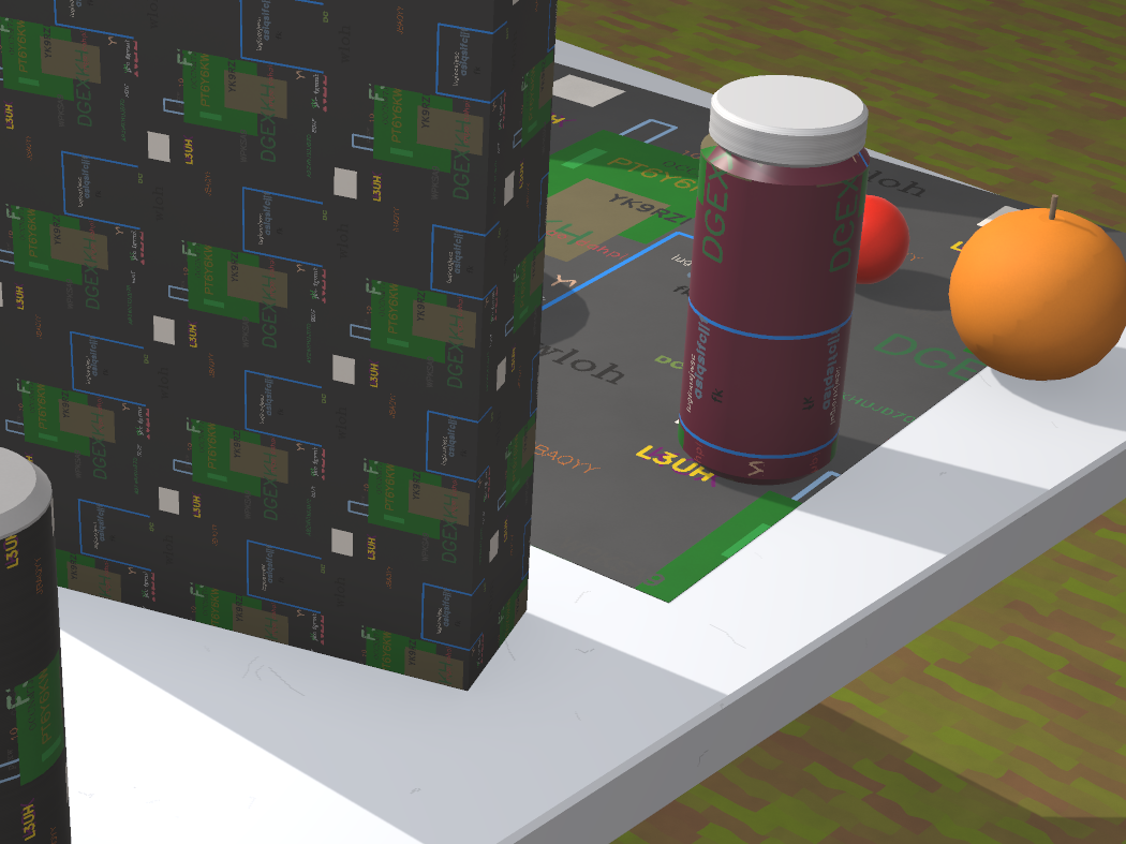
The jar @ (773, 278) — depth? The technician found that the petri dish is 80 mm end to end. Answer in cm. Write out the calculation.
Real span ~ 15.4 cm
Edge pixels: (757, 483), (791, 76)
Span in pixels = sqrt((791 - 757)**2 + (483 - 76)**2) = 408 px
Focal length ~ 2540 px
Distance from the camera = focal length * real span / span in pixels = 2540 * 15.4 / 408 = 95.9 cm
